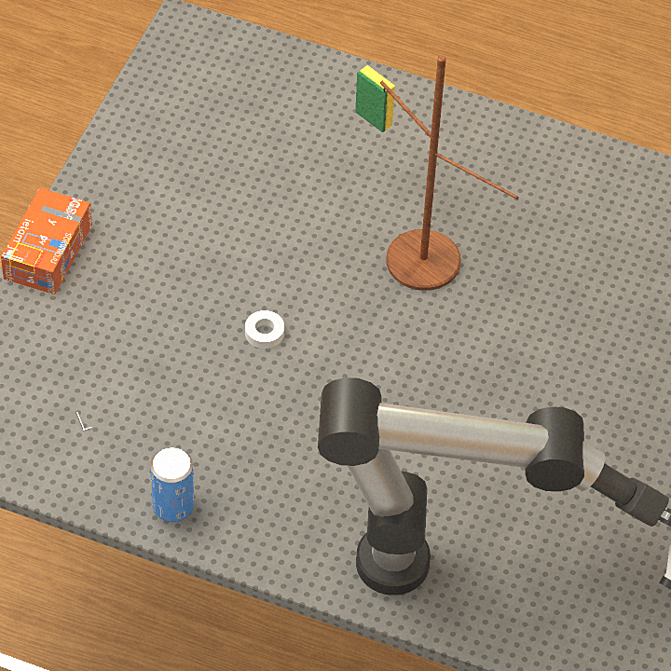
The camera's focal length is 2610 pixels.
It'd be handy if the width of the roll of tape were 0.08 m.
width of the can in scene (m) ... 0.06
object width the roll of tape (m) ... 0.06
